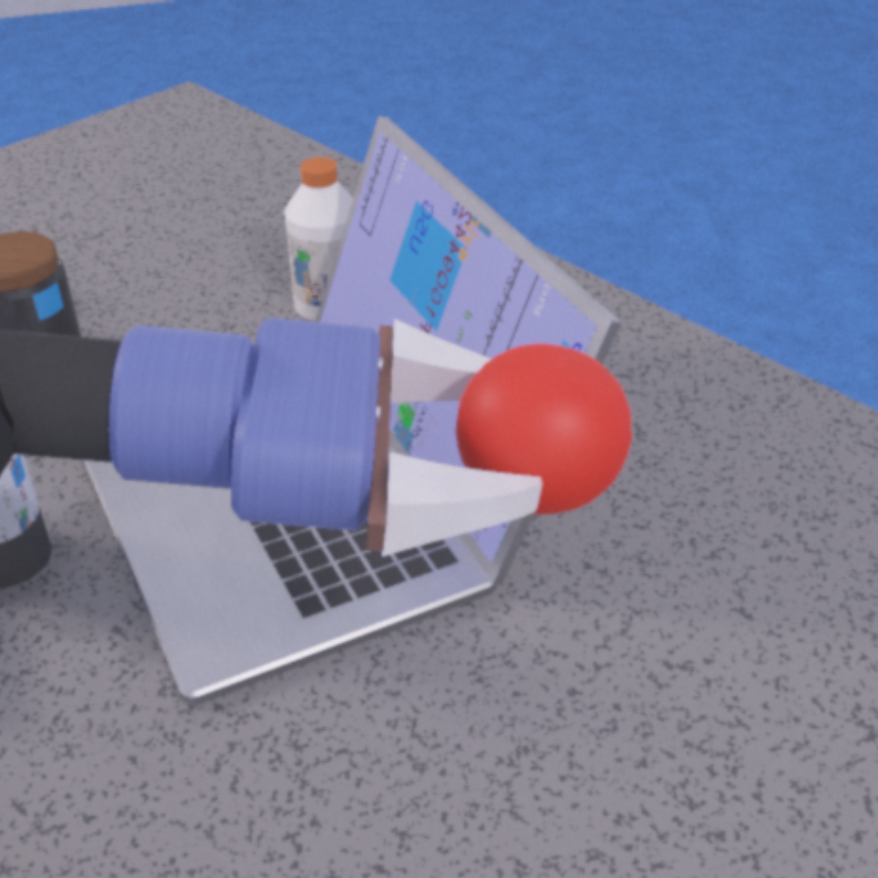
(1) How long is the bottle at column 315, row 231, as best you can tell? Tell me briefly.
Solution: Approximately 12 cm.
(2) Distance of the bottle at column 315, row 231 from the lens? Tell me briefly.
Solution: The bottle at column 315, row 231 sits about 96 cm away.
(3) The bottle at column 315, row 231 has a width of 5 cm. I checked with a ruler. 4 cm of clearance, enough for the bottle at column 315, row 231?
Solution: no
